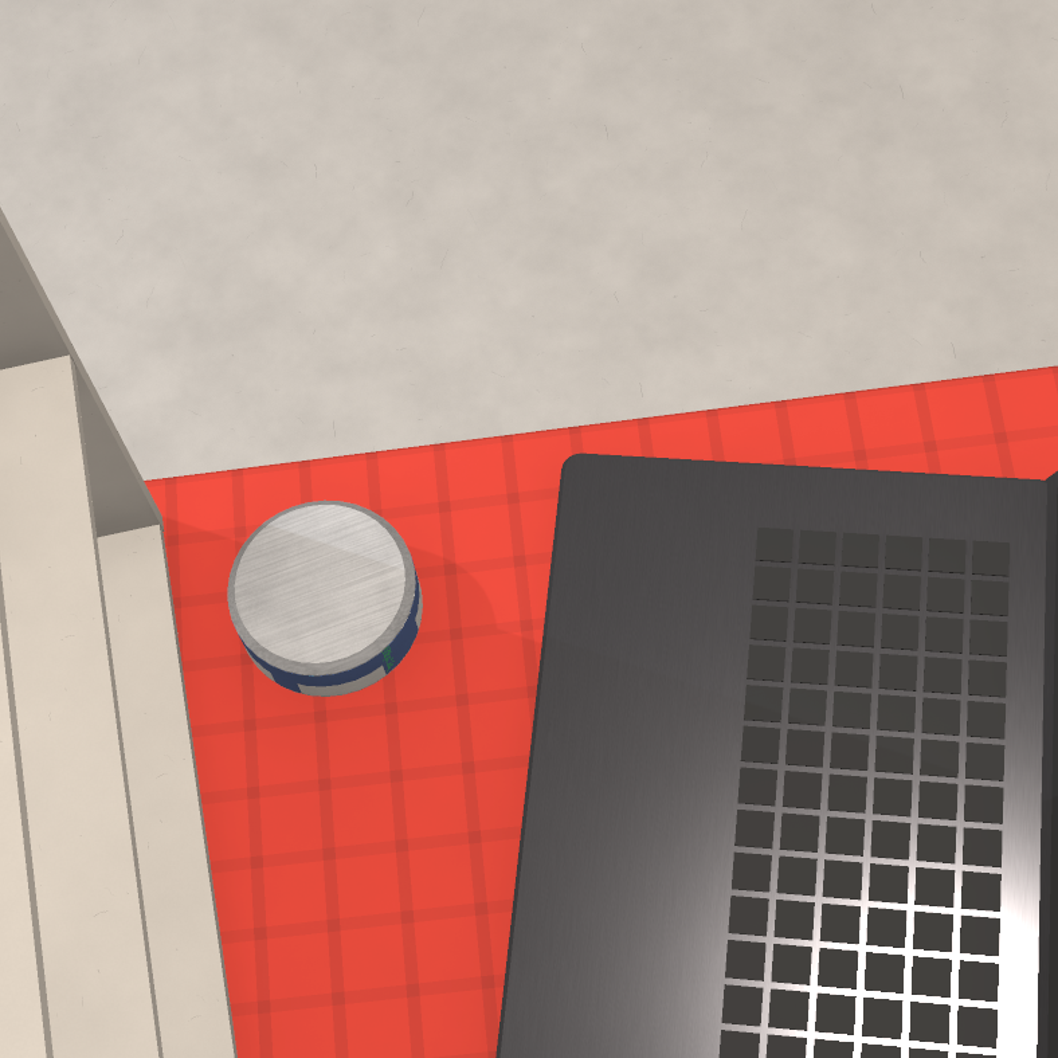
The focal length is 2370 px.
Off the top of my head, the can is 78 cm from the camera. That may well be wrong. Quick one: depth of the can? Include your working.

True size ≈ 8.3 cm
Edges: (242, 640), (409, 556)
Size in pixels = √((409 − 242)² + (640 − 556)²) = 187 px
Distance from the camera = focal length × true size / size in pixels = 2370 × 8.3 / 187 = 105.2 cm
